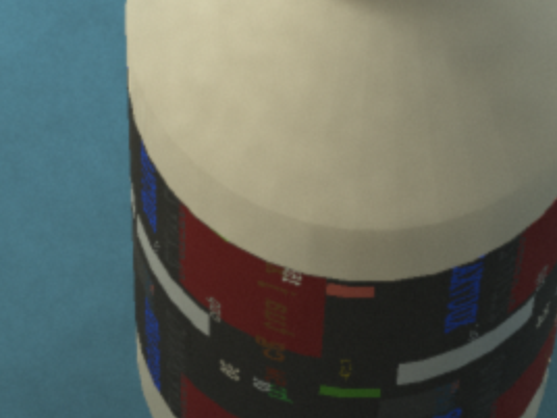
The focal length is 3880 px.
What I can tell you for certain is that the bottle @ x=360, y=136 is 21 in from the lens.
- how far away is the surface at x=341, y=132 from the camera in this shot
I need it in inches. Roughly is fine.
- 21 in.
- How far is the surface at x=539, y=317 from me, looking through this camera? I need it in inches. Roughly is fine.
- 24 in.
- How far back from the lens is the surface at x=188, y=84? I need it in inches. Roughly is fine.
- 21 in.
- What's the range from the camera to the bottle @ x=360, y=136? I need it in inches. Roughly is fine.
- 21 in.
